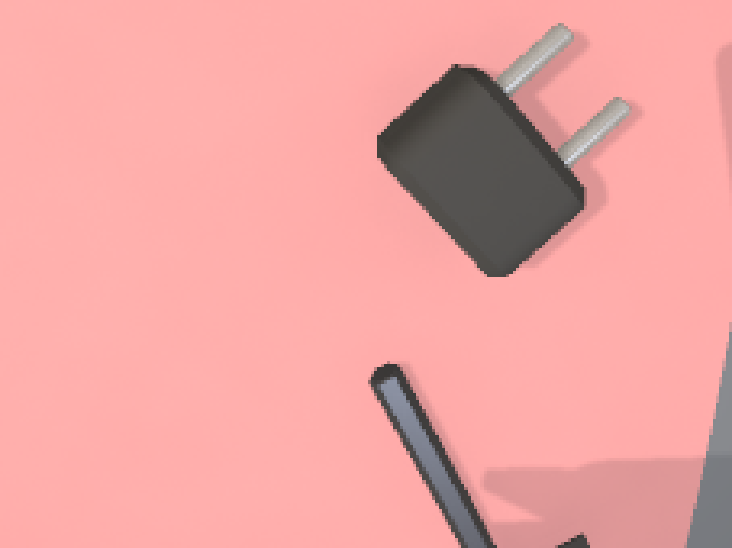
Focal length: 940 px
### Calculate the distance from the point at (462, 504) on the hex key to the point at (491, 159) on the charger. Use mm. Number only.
85

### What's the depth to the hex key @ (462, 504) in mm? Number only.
211

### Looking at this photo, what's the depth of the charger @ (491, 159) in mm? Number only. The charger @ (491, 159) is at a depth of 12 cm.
120

